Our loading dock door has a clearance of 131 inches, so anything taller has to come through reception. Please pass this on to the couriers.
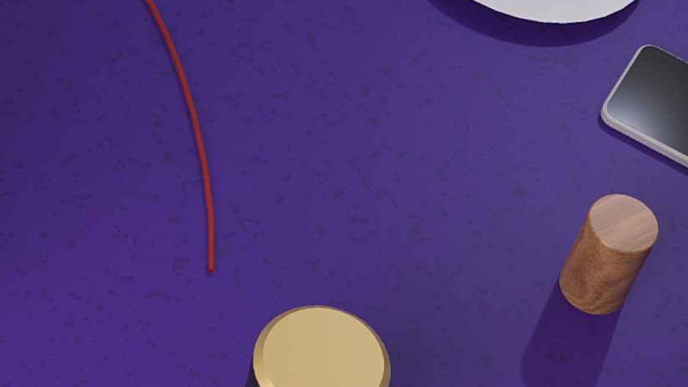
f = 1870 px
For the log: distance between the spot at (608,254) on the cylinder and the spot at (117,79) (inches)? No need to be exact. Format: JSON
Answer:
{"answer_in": 12}
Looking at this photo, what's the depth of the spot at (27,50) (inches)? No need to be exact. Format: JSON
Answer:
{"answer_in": 44}
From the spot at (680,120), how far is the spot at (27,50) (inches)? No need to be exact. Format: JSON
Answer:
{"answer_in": 16}
